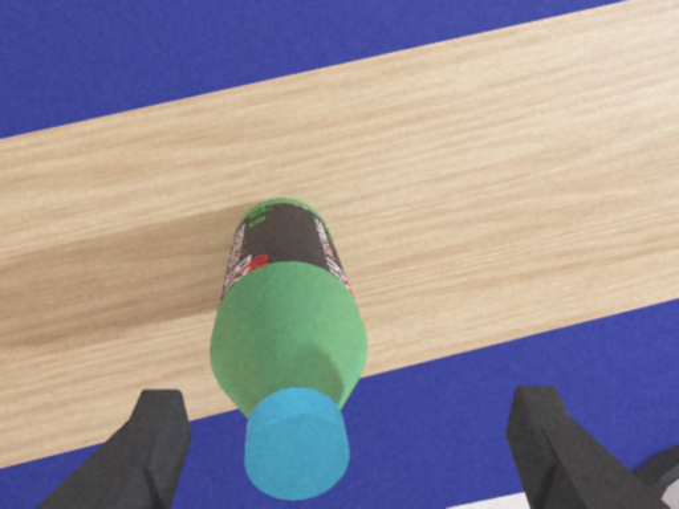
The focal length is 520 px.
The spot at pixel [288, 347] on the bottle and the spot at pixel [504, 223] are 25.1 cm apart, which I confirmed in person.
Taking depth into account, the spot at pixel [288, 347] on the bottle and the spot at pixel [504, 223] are 25.1 cm apart.
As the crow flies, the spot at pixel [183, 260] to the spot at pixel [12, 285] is 11.7 cm.
